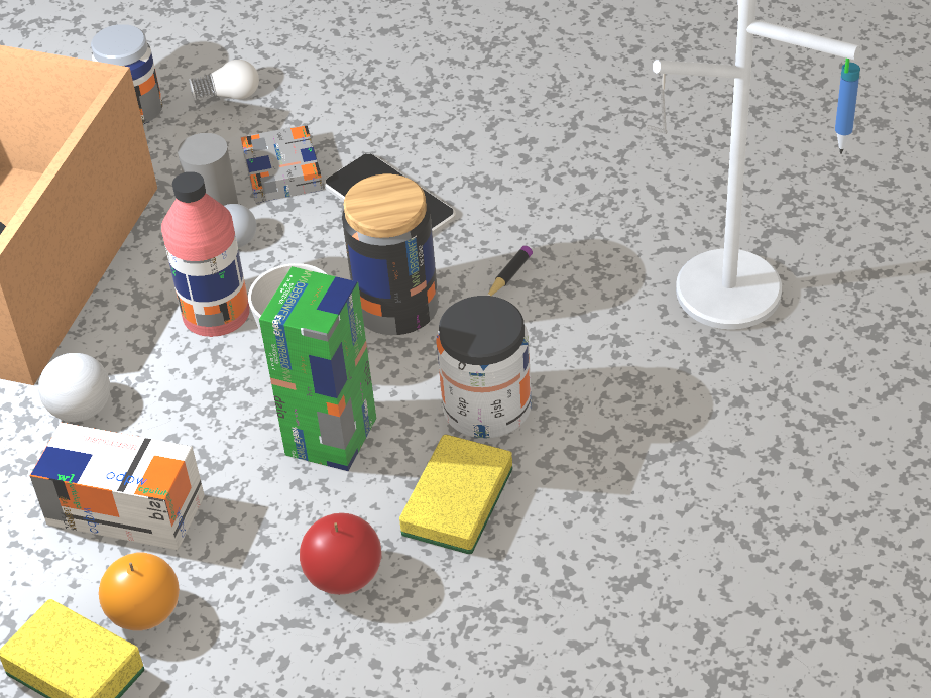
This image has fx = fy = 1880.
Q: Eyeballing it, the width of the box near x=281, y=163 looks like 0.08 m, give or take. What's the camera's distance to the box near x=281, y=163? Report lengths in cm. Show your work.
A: Real size ≈ 7.4 cm
Edges: (247, 170), (315, 157)
Size in pixels = √((315 - 247)² + (170 - 157)²) = 69 px
Distance from the camera = focal length · real size / size in pixels = 1880 · 7.4 / 69 = 201.6 cm
